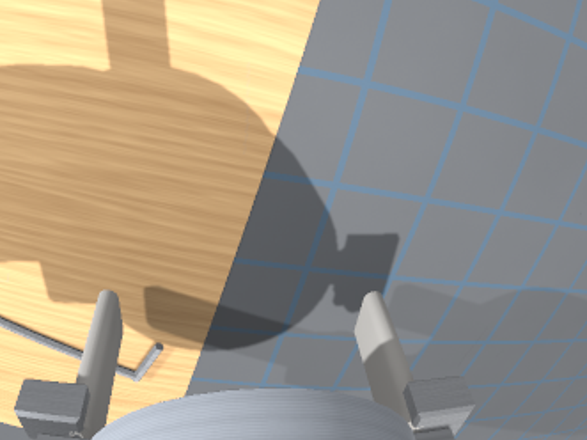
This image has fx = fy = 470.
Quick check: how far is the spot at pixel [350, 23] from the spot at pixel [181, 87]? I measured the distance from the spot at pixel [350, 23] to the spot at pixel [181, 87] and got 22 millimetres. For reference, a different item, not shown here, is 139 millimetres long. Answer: 22 millimetres
